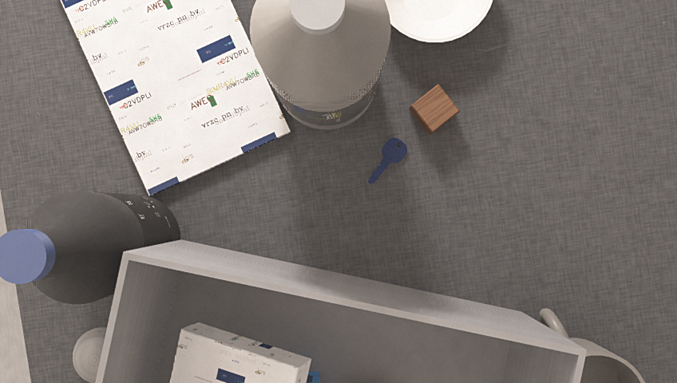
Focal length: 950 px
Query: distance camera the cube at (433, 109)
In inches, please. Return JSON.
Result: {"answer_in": 31.4}
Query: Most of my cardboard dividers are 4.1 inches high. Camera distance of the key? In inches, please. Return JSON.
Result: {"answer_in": 32.3}
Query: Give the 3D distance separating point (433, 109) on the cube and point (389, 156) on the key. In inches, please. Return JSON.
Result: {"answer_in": 2.3}
